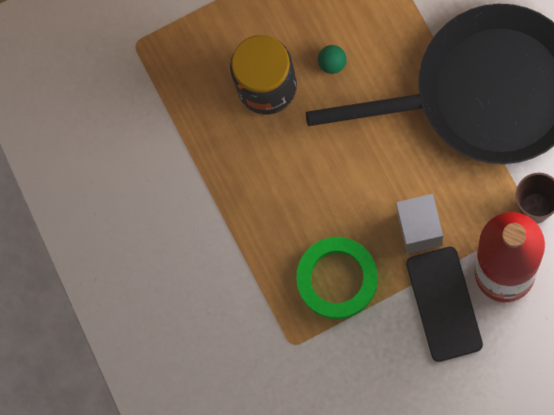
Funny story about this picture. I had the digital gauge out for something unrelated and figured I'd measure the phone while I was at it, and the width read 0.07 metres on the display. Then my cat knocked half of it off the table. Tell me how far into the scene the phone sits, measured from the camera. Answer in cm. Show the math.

Real size = 7.0 cm (from the question)
Endpoints: (419, 311), (468, 297)
Size in pixels = sqrt((468 - 419)^2 + (311 - 297)^2) = 51 px
Focal length ≈ 2130 px
Depth = focal length * real size / size in pixels = 2130 * 7.0 / 51 = 292.4 cm
